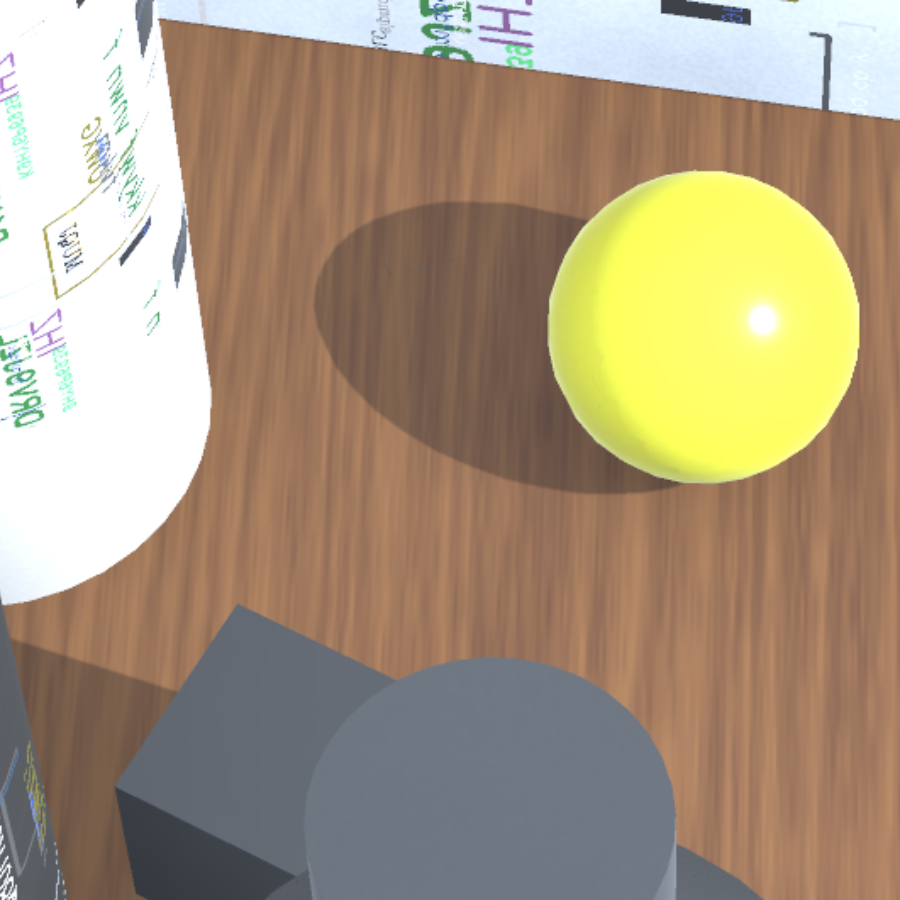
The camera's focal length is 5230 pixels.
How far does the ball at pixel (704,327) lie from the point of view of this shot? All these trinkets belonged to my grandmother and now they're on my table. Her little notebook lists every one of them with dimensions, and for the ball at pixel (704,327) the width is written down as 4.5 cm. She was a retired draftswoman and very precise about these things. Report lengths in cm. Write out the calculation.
Real span = 4.5 cm (given)
Edges: (548, 327), (858, 327)
Span in the image = 858 - 548 = 310 px
Depth = focal length × real span / span in the image = 5230 × 4.5 / 310 = 75.9 cm
